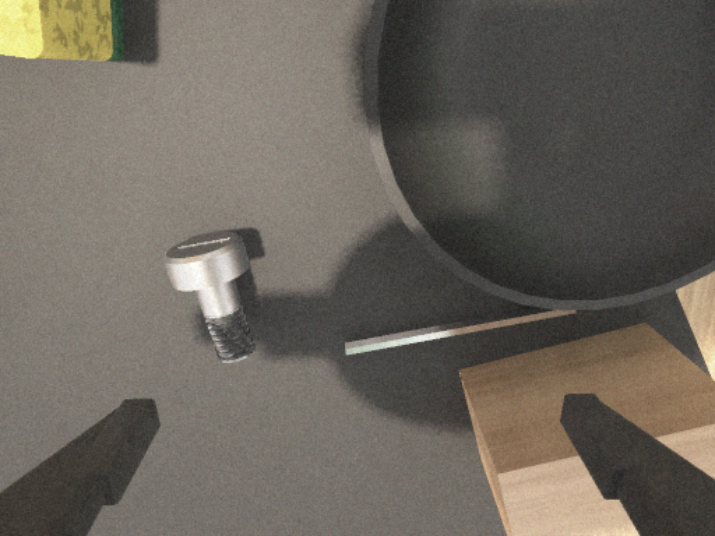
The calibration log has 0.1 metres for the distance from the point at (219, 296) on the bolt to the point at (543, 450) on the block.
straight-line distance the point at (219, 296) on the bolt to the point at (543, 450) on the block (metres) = 0.1
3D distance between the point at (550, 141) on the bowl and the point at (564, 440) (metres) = 0.08
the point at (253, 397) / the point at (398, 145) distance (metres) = 0.11
